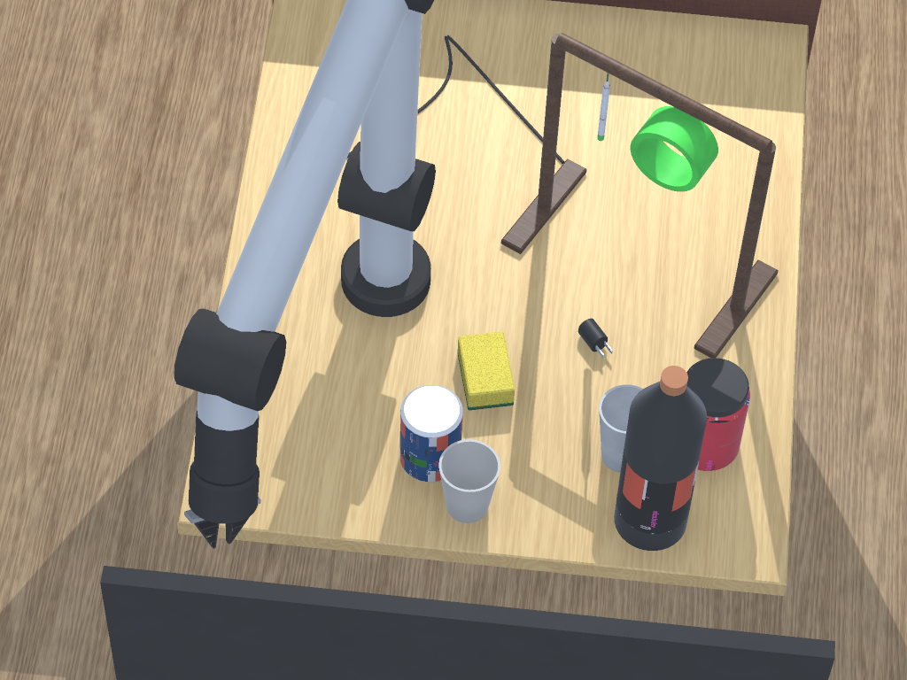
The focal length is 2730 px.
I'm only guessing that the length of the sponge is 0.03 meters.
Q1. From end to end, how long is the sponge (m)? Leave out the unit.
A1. 0.09

